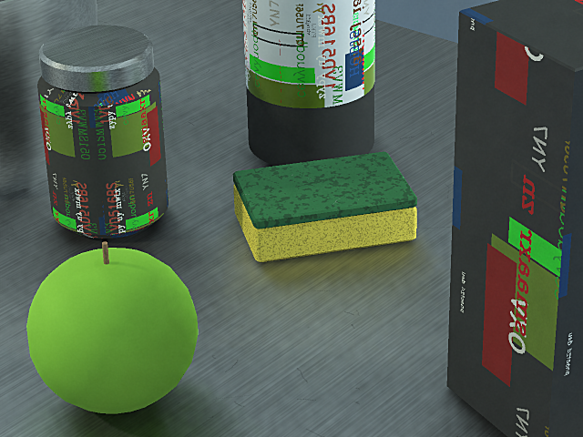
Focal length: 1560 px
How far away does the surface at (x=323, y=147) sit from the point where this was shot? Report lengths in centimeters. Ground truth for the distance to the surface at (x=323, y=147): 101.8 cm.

101.8 cm

